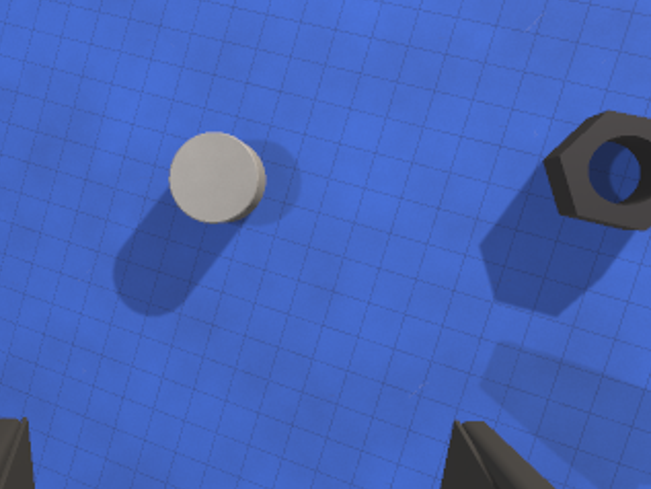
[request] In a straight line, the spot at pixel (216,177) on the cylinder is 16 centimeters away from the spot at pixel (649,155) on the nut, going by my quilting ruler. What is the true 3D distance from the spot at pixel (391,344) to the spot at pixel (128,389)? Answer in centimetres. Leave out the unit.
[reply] 12
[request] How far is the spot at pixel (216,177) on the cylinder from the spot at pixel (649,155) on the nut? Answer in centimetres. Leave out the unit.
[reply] 16
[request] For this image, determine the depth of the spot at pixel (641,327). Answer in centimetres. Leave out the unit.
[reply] 27
